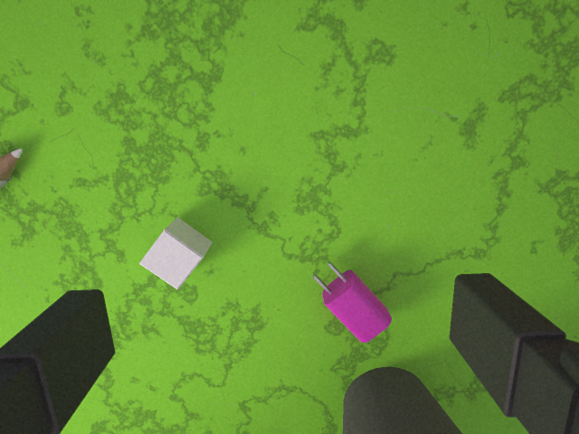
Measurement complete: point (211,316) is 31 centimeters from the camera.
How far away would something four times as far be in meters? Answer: 1.24m
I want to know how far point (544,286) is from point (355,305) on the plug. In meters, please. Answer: 0.165m
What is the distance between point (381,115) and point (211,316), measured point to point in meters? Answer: 0.212m
